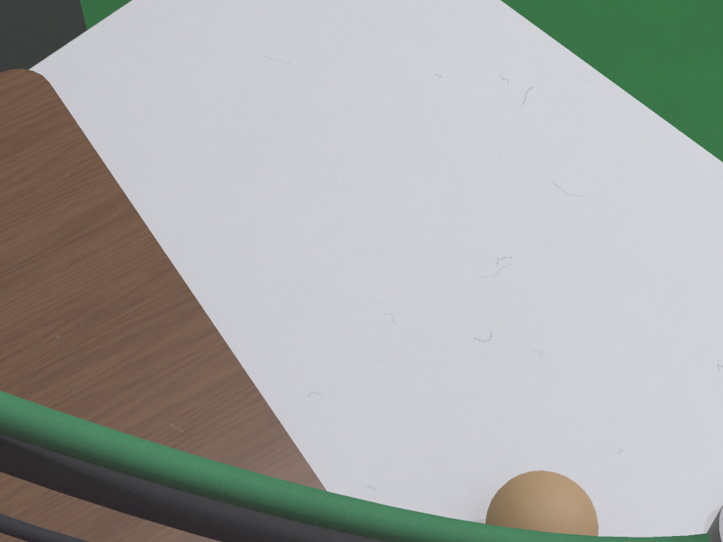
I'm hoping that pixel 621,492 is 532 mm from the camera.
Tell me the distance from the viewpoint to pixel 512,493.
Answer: about 492 mm
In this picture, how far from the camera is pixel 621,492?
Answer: about 530 mm
